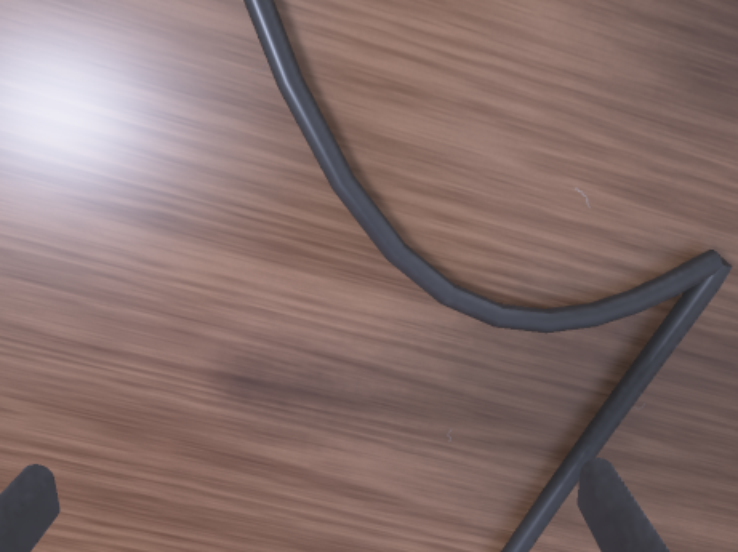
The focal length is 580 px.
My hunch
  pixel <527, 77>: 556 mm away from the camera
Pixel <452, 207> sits 138 mm from the camera.
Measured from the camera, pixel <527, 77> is 129 mm away.
